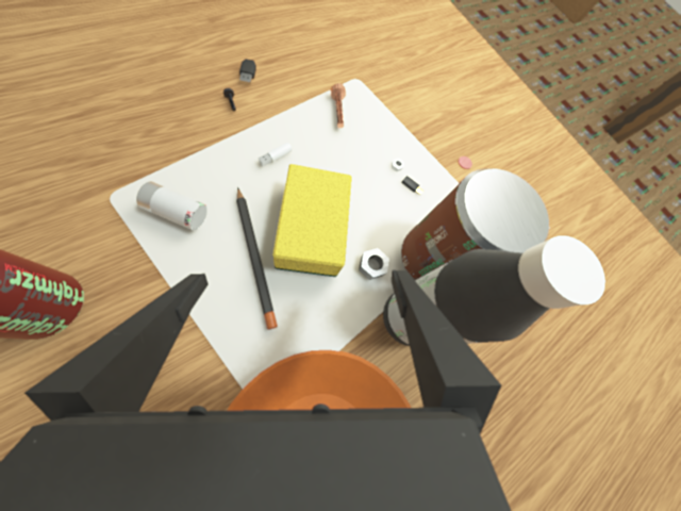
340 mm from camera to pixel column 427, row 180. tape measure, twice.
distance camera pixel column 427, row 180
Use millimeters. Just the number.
340
